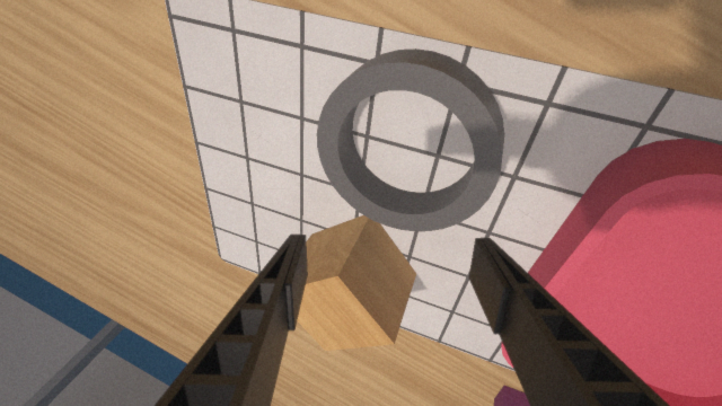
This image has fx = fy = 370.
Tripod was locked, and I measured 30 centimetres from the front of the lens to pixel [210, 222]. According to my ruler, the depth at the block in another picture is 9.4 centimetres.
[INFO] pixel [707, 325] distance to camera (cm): 19.3
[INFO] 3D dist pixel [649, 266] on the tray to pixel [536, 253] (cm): 5.1
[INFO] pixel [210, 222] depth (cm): 30
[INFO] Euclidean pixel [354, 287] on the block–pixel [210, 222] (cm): 16
